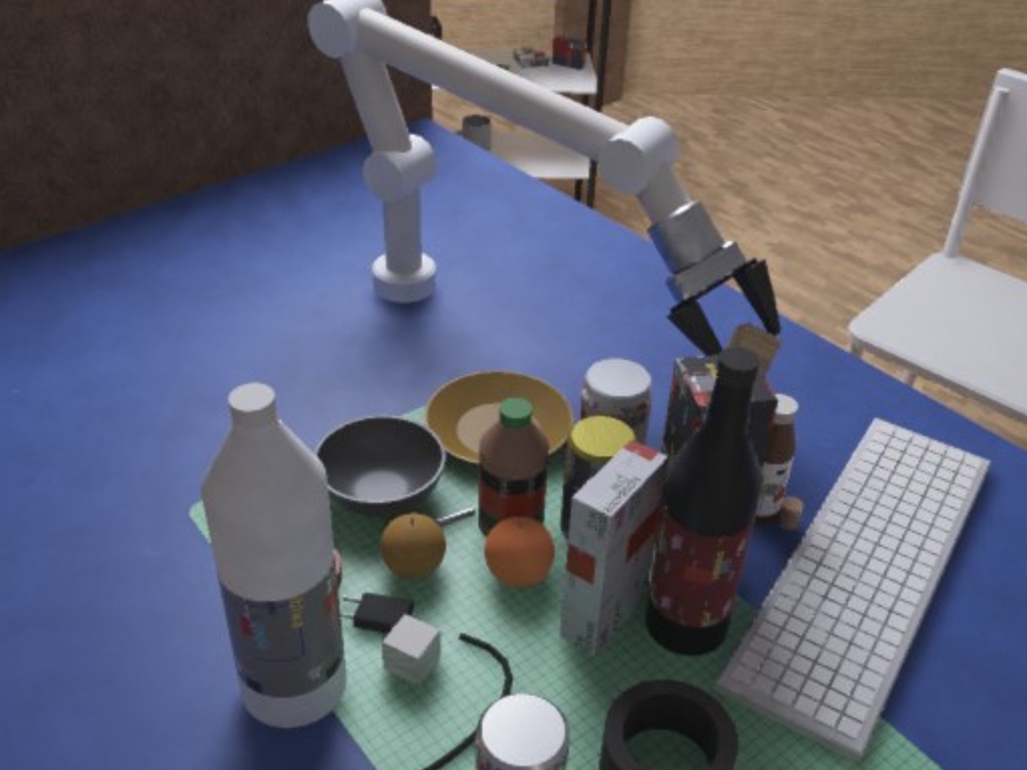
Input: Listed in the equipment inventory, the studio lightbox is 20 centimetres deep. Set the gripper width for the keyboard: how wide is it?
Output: approximately 13 centimetres
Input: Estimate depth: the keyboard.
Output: approximately 102 centimetres
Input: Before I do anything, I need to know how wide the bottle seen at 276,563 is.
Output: approximately 8 centimetres
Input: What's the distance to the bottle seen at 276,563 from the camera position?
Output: approximately 77 centimetres
